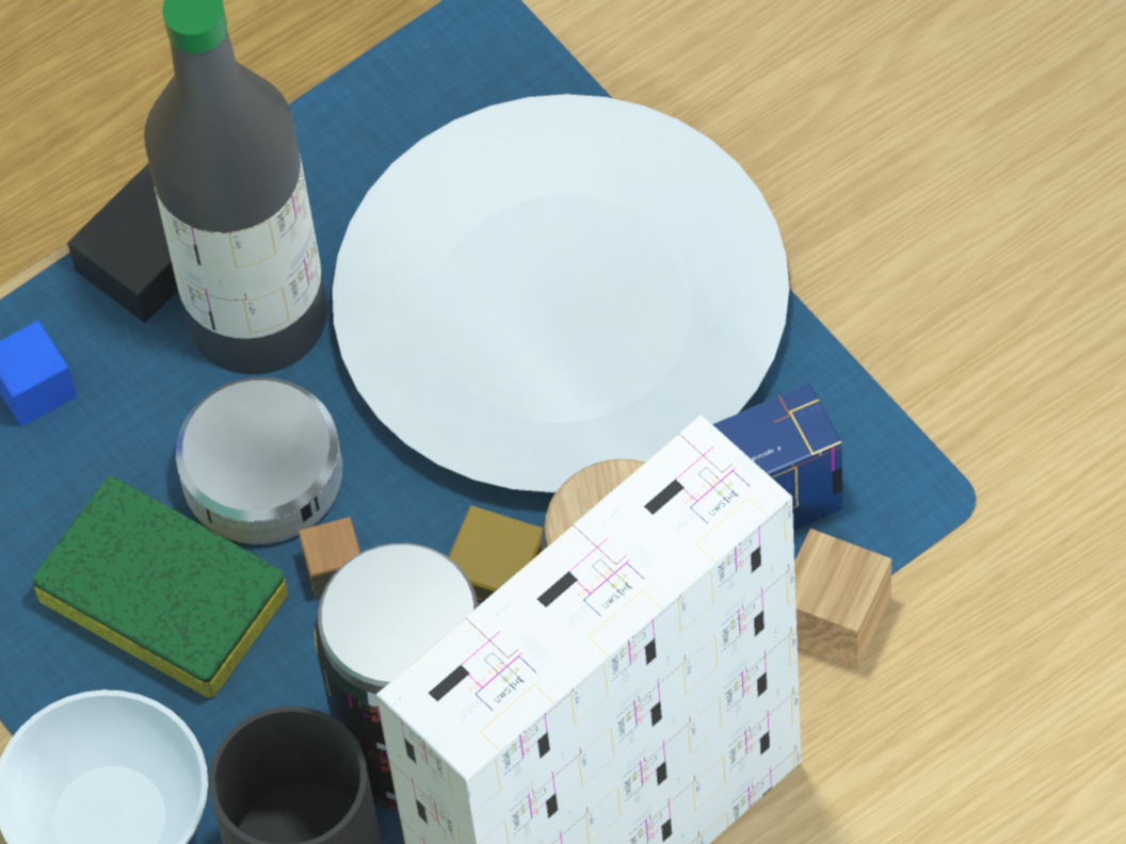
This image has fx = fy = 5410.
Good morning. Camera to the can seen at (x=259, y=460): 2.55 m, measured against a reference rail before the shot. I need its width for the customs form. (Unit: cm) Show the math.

Depth = 255.0 cm (given)
Edge pixels: (179, 475), (338, 446)
Size in pixels = √((338 - 179)² + (475 - 446)²) = 162 px
Actual size = depth × size in pixels / focal length = 255.0 × 162 / 5410 = 7.6 cm
